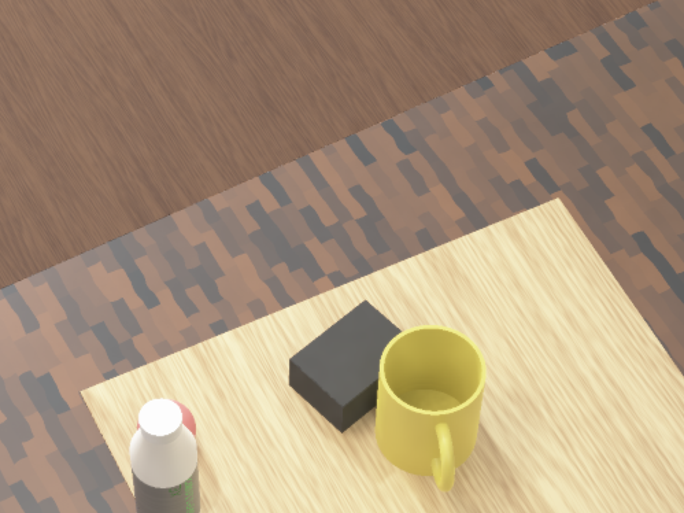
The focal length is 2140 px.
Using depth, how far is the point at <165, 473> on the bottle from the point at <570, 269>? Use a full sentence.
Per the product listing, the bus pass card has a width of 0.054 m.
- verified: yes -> The segment joining the point at <165, 473> on the bottle and the point at <570, 269> has a length of 0.42 m.
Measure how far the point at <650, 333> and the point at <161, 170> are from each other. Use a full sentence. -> The vector from the point at <650, 333> to the point at <161, 170> has a length of 1.12 m.
